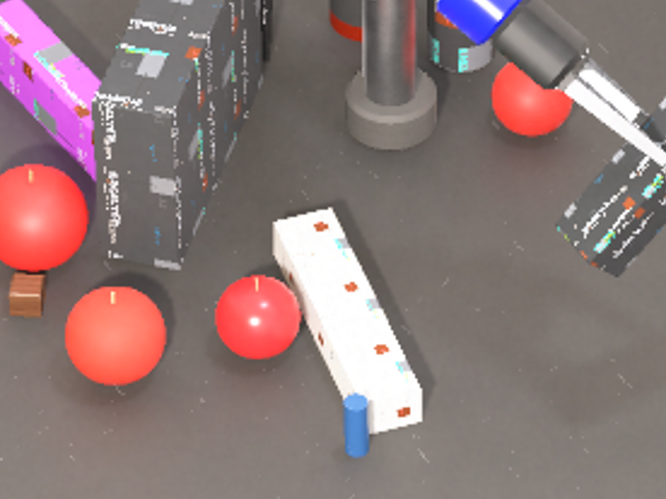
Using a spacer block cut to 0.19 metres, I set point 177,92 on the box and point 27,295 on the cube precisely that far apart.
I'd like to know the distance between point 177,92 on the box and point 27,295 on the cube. 0.19 metres
